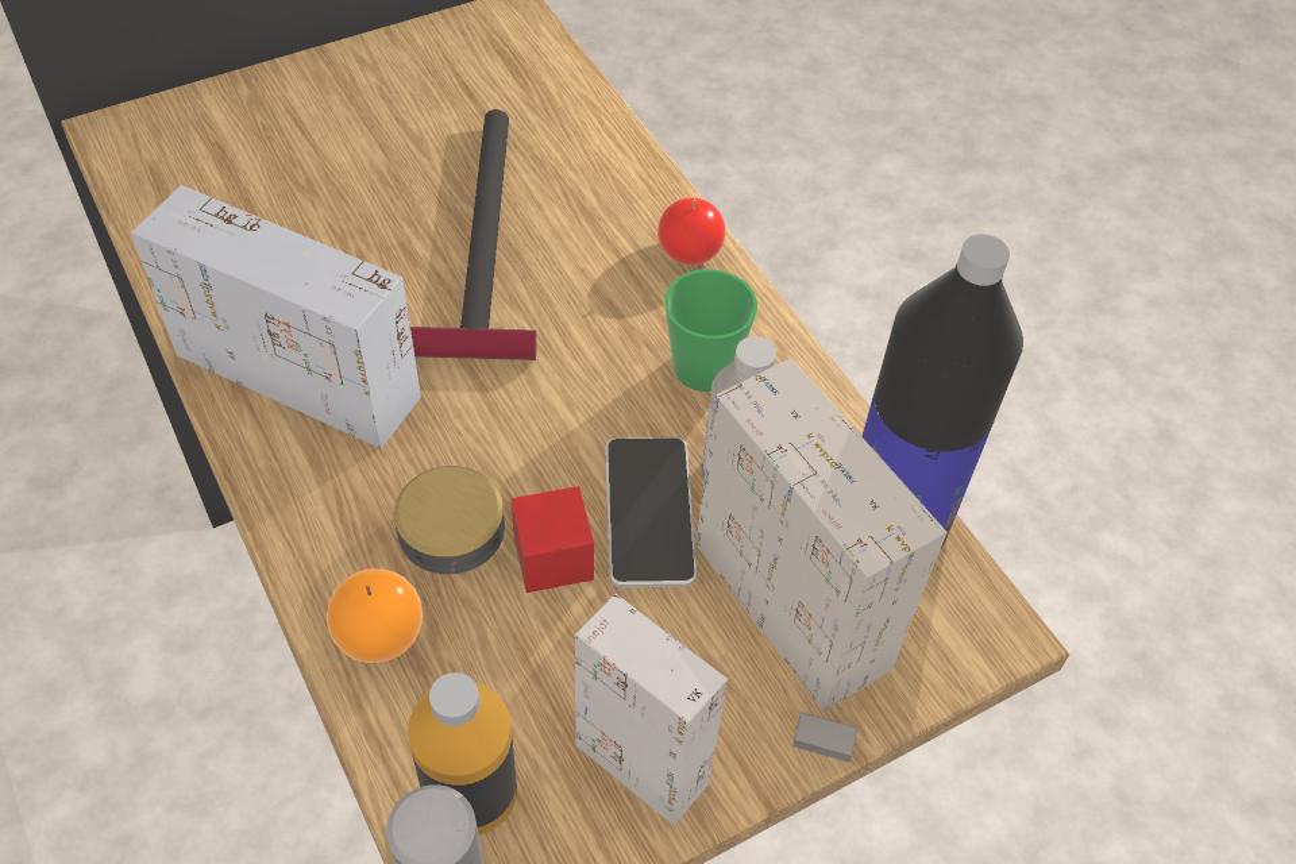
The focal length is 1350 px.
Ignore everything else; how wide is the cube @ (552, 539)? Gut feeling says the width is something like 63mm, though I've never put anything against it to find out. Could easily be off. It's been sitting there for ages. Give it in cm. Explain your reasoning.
Distance ≈ 101.9 cm
Edge pixels: (515, 546), (590, 531)
Apparent span = √((590 - 515)² + (546 - 531)²) = 76 px
Physical span = distance × apparent span / focal length = 101.9 × 76 / 1350 = 5.7 cm
